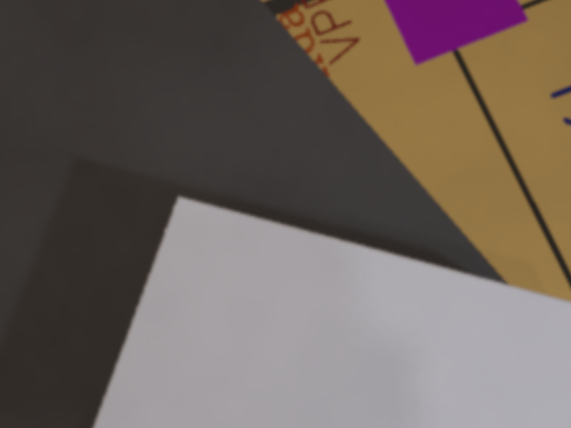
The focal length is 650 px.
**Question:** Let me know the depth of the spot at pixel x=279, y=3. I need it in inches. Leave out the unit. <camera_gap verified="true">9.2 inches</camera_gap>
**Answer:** 9.2

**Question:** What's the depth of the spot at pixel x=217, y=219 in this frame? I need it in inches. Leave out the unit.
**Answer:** 6.8

